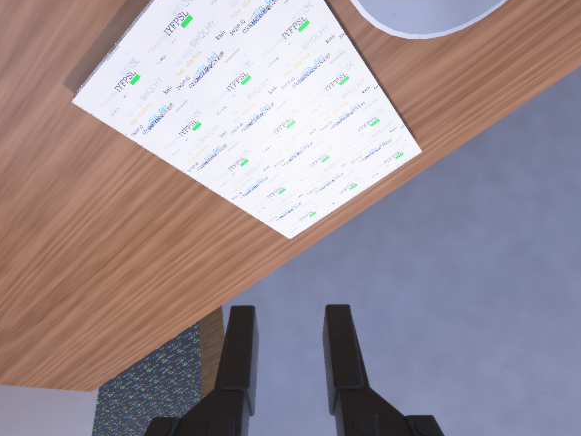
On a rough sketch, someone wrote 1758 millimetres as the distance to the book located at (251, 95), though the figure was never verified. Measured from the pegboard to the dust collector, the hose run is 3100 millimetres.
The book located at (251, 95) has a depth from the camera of 245 millimetres.
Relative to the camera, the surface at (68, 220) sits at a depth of 309 millimetres.
